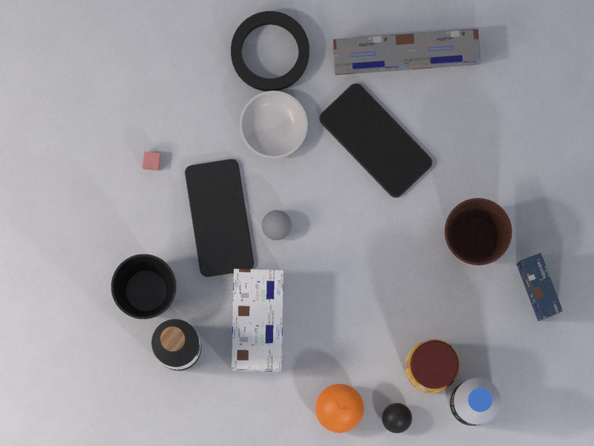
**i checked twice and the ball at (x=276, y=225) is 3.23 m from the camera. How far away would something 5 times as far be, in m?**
16.15

